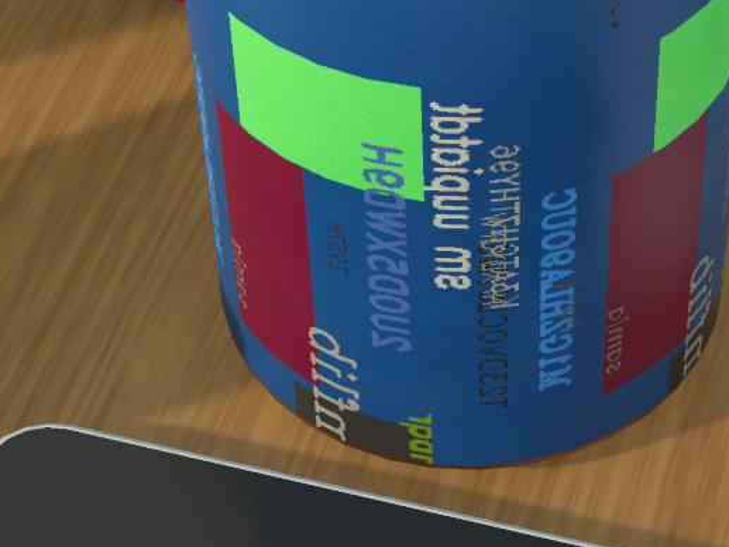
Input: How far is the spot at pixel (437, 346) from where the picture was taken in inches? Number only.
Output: 13.8
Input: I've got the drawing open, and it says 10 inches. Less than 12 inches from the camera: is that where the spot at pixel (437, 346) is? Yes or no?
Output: Yes.
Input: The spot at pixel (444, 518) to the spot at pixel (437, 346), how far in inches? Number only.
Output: 0.7
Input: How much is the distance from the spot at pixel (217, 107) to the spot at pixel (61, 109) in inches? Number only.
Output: 2.5
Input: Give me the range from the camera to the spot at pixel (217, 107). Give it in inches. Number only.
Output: 9.8
